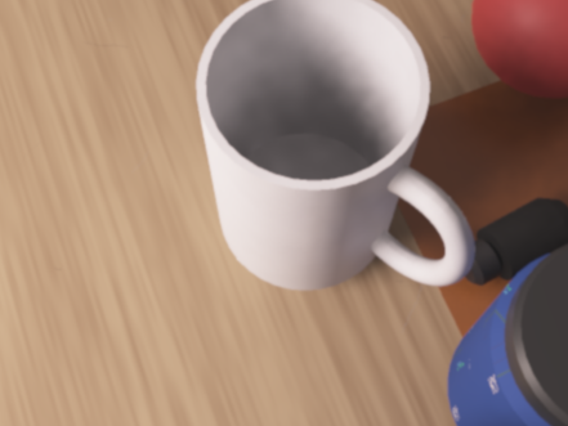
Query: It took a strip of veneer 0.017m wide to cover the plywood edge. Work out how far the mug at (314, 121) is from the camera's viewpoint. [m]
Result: 0.386 m
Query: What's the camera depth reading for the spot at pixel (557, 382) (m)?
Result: 0.256 m
